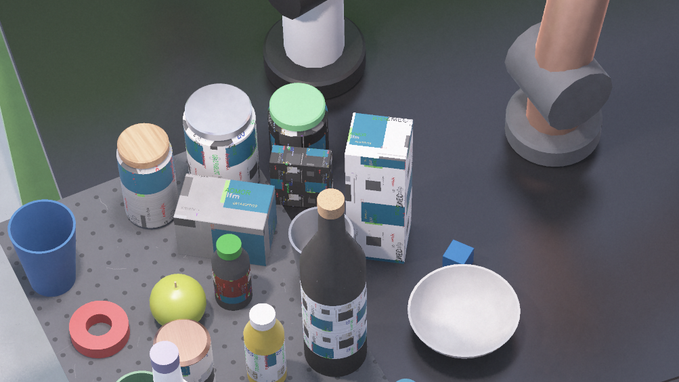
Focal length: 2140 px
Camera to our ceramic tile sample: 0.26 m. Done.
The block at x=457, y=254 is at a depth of 2.64 m.
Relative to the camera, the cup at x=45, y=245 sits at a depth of 2.64 m.
